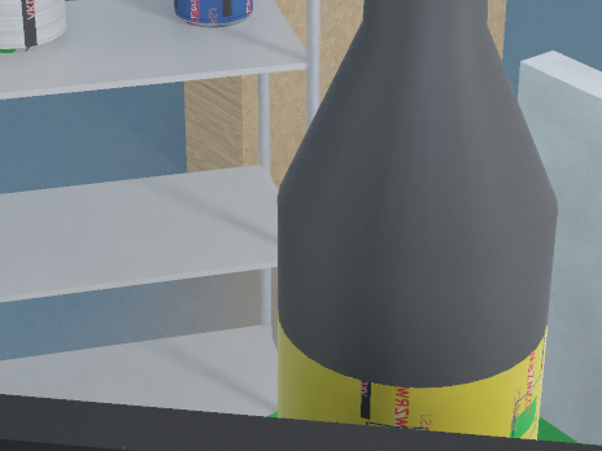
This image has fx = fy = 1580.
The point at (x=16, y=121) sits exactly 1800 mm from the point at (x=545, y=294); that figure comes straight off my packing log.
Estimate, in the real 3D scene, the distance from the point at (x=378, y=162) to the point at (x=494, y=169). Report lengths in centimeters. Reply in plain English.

I get 2.2 centimetres.

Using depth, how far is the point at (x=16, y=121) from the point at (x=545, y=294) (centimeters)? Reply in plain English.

It's 180 centimetres, as stated.

